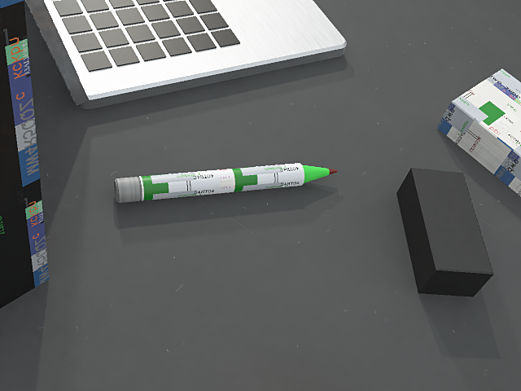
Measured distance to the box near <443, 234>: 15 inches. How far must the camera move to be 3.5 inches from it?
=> 11.5 inches.
